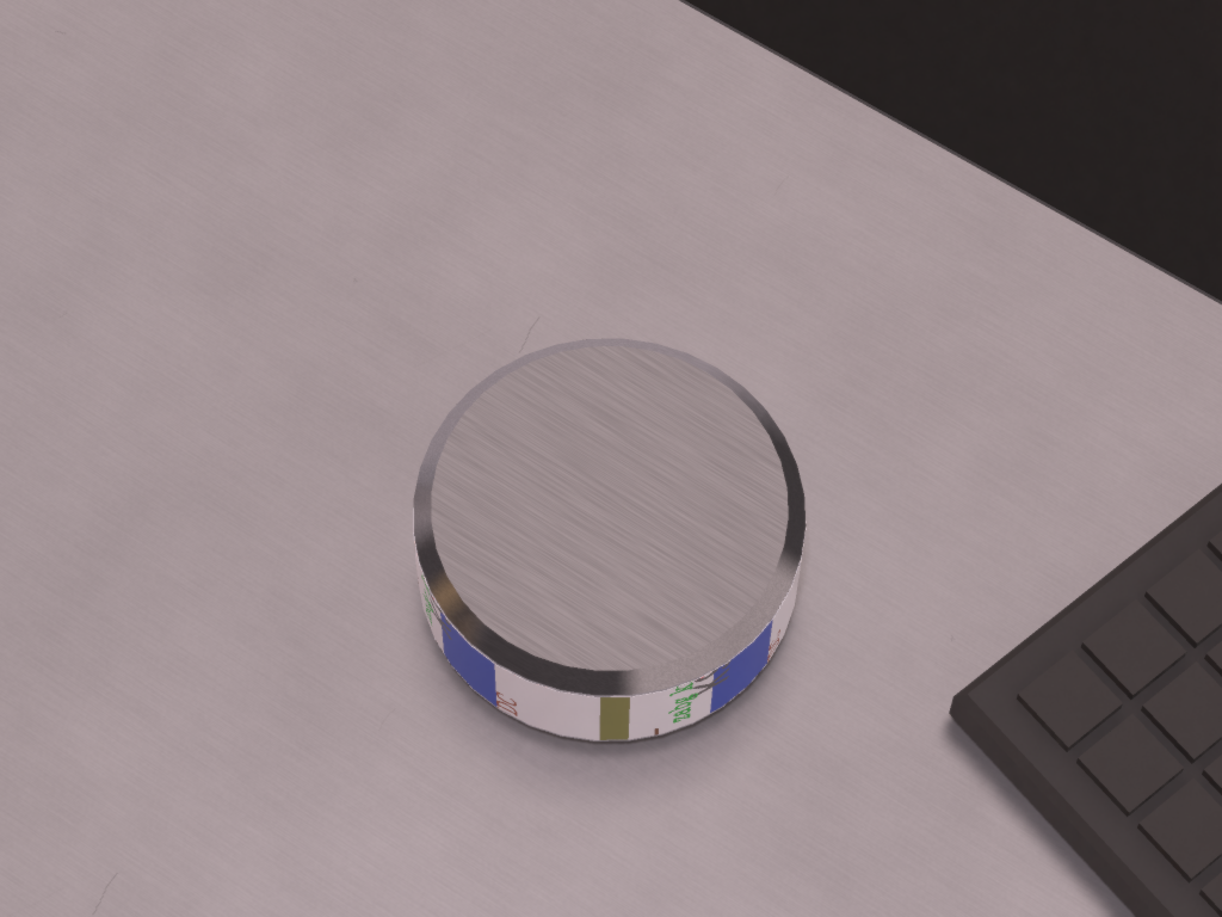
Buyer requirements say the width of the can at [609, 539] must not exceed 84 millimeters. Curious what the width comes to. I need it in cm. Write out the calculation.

Distance ~ 74.0 cm
Opposite edges: (414, 540), (803, 540)
Size in pixels = 803 - 414 = 389 px
Focal length ~ 3450 px
True size = distance * size in pixels / focal length = 74.0 * 389 / 3450 = 8.3 cm
